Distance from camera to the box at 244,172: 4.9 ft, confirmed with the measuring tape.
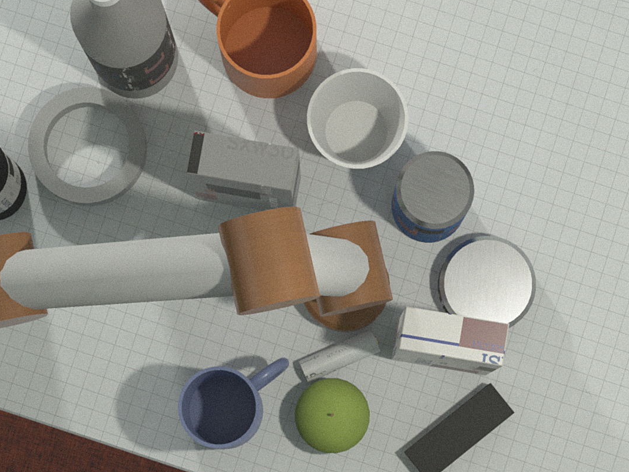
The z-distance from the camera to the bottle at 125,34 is 4.8 ft.
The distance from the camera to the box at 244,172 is 4.9 ft.
